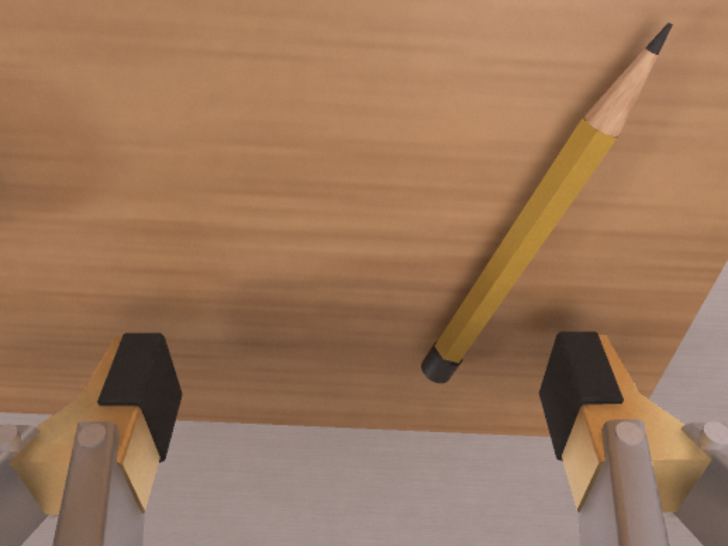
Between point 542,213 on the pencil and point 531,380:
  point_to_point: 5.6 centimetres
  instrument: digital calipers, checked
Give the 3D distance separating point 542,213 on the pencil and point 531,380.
I'll go with the given 5.6 centimetres.
